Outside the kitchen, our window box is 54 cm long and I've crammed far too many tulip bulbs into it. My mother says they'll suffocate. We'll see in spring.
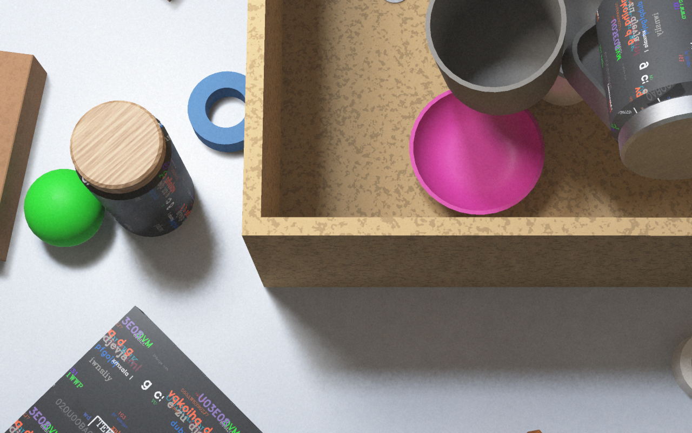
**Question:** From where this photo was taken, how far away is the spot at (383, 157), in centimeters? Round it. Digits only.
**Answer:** 76

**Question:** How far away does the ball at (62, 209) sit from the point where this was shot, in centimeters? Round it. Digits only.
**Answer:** 69

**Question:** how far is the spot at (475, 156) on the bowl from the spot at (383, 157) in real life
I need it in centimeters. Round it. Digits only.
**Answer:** 7

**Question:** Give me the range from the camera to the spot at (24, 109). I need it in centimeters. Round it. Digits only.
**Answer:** 74

